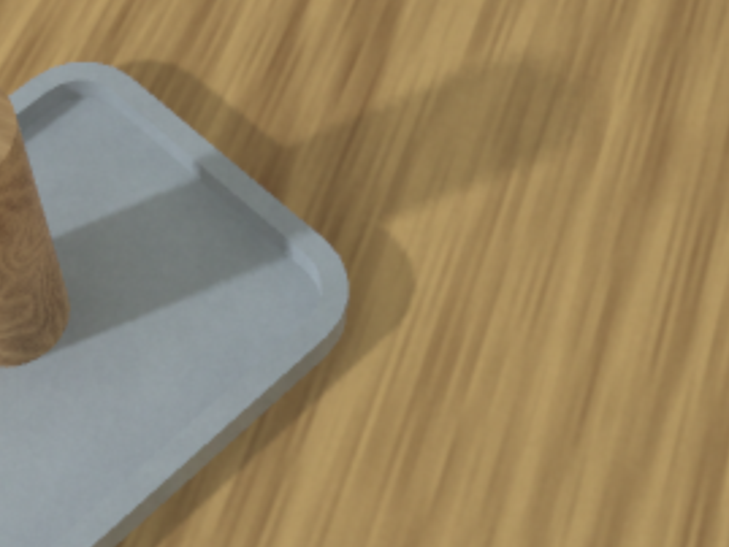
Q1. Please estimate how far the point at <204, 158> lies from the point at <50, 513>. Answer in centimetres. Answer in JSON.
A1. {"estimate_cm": 11.1}

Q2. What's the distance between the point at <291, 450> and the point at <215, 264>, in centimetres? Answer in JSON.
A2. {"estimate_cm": 5.9}

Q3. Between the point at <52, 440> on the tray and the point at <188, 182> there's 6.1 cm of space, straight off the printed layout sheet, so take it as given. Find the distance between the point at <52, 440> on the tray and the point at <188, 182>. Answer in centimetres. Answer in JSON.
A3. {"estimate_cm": 6.1}

